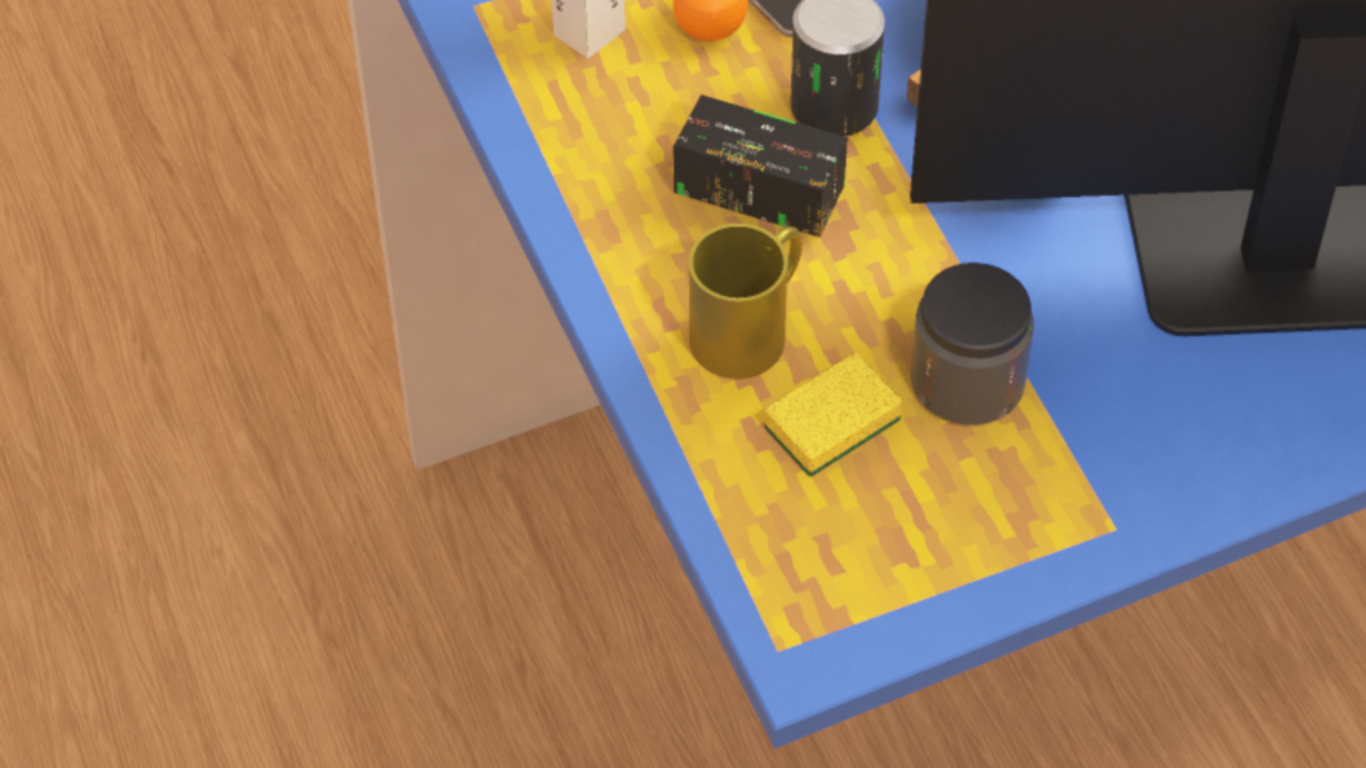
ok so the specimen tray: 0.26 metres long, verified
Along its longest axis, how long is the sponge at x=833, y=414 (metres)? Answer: Around 0.09 metres
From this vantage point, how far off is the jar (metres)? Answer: Around 1.97 metres
